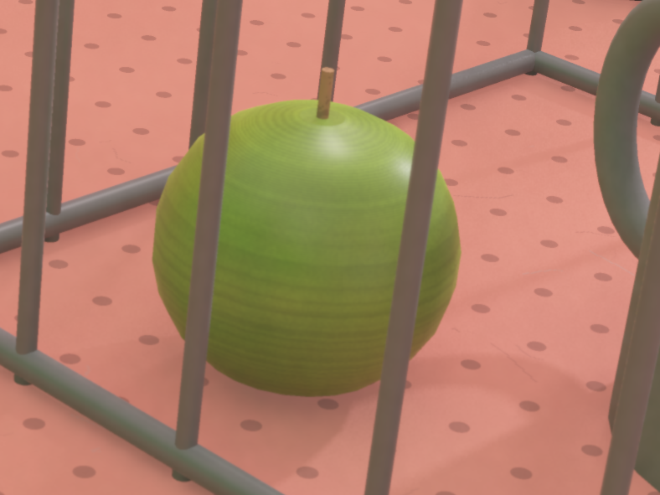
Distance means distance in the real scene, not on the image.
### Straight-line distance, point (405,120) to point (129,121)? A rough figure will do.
About 8 centimeters.

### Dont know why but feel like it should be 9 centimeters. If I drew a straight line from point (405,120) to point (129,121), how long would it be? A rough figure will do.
About 8 centimeters.

